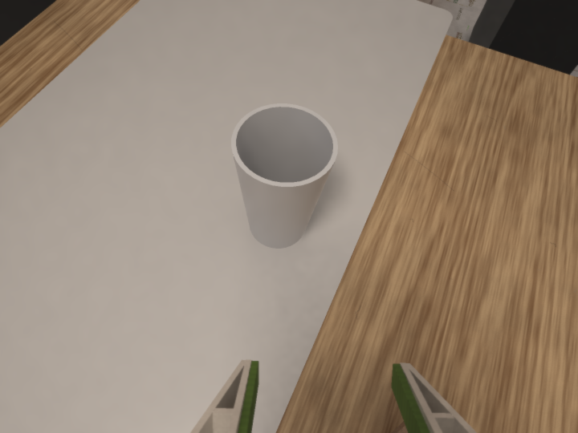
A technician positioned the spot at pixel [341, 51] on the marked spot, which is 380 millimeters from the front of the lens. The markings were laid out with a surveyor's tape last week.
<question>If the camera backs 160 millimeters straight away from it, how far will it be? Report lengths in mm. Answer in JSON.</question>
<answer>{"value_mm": 540}</answer>
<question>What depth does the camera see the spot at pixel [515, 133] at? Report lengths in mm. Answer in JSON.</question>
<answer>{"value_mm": 346}</answer>
